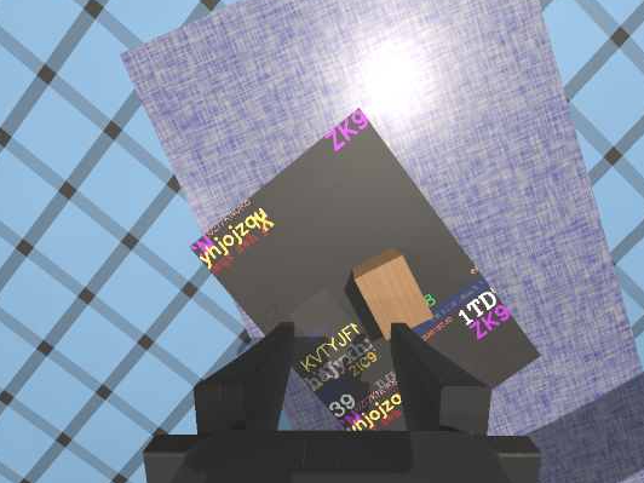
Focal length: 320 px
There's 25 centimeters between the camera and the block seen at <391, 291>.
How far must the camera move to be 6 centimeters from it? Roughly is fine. 19 centimeters
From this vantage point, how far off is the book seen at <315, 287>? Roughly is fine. approx. 30 centimeters
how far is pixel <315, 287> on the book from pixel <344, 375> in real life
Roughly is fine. approx. 9 centimeters
